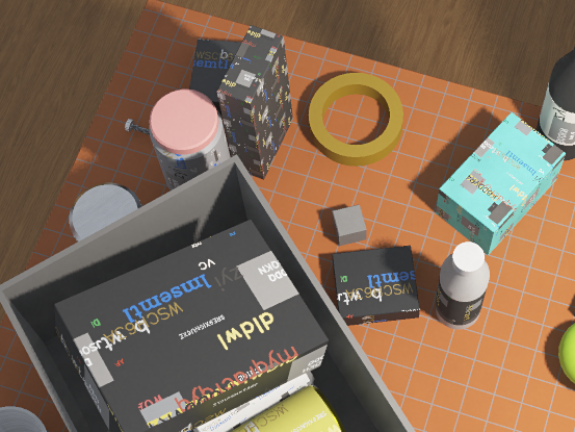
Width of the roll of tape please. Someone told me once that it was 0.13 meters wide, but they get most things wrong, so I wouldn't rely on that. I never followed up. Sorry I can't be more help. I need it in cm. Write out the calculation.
Depth ≈ 140.1 cm
Endpoints: (309, 119), (402, 119)
Apparent span = 402 - 309 = 93 px
Focal length ≈ 1260 px
Physical span = depth × apparent span / focal length = 140.1 × 93 / 1260 = 10.3 cm
